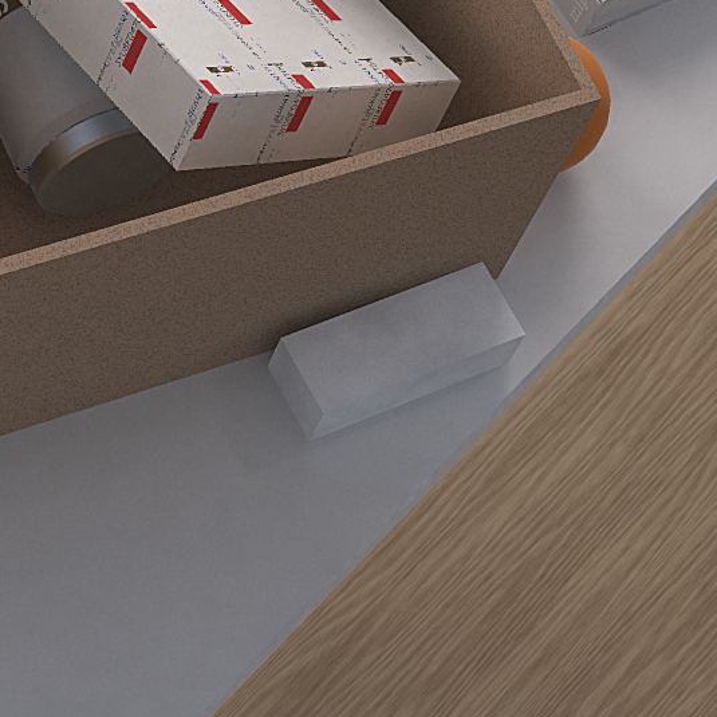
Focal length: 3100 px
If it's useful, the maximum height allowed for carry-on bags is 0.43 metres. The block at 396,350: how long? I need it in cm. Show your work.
Distance from the camera ≈ 148.3 cm
Endpoints: (283, 394), (507, 305)
Apparent size = √((507 - 283)² + (394 - 305)²) = 241 px
Real size = distance from the camera × apparent size / focal length = 148.3 × 241 / 3100 = 11.5 cm
